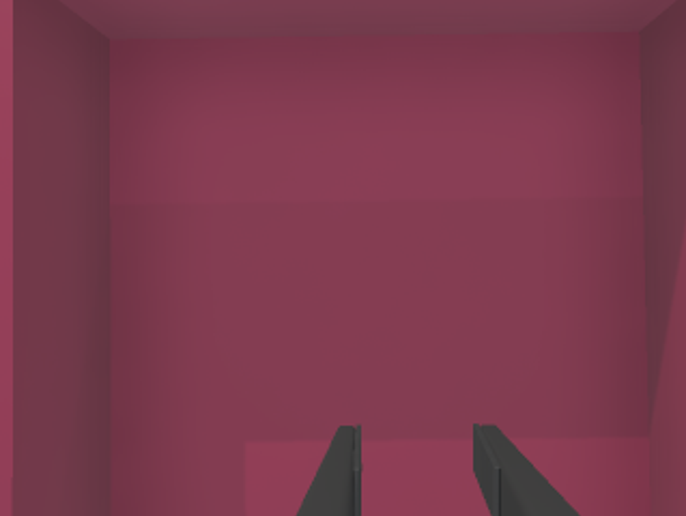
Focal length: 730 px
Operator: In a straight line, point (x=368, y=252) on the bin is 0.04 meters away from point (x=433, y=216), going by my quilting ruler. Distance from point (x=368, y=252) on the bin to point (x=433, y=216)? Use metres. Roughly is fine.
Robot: 0.04 meters
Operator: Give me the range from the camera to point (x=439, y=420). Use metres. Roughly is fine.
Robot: 0.4 meters
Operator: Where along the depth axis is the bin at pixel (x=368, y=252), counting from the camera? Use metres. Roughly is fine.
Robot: 0.4 meters
